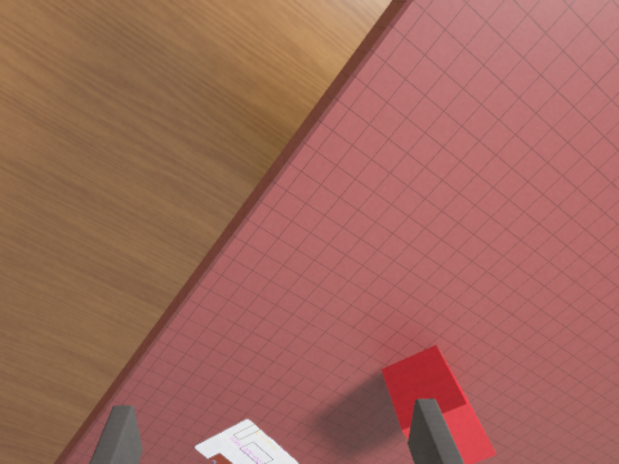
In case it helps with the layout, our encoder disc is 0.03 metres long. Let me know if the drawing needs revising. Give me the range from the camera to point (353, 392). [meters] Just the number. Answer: 0.318
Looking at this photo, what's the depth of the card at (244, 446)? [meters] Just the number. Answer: 0.334
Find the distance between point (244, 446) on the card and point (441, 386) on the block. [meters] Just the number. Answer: 0.165
